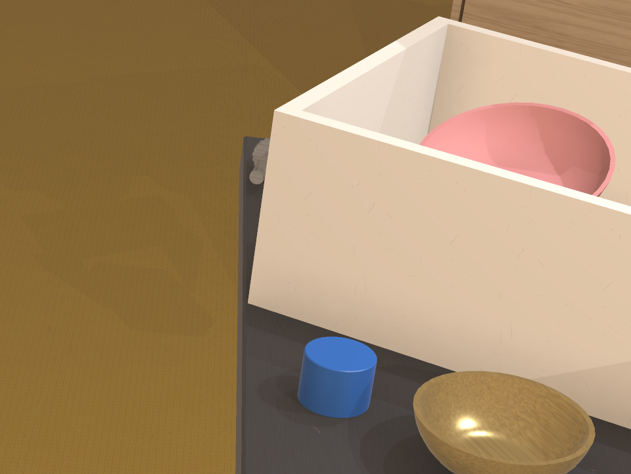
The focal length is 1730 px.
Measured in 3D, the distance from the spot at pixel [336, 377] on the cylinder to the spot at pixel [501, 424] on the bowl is 9 centimeters.
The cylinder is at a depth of 89.1 centimeters.
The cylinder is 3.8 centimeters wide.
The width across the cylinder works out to 3.8 centimeters.
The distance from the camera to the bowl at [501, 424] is 91.4 centimeters.
